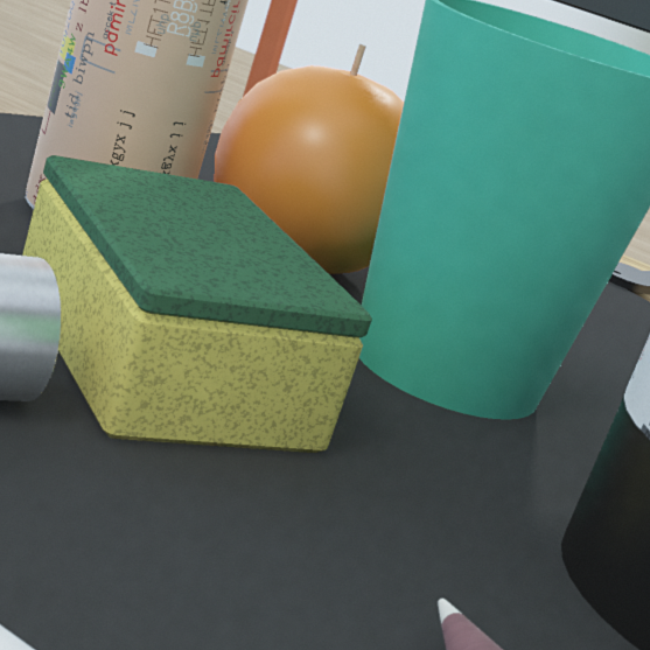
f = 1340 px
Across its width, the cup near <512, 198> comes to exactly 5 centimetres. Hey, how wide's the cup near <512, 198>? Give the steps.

Real size = 5.0 cm (from the question)
There's nothing to calculate: the width is 5.0 cm.
